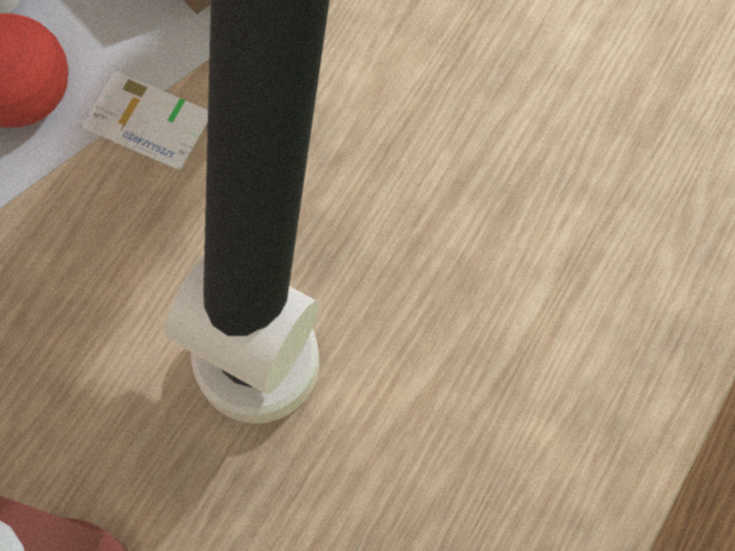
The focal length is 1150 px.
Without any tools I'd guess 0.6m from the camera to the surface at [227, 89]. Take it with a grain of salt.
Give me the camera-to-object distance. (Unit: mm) 513 mm.
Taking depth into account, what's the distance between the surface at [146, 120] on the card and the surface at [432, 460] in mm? 338 mm or so.
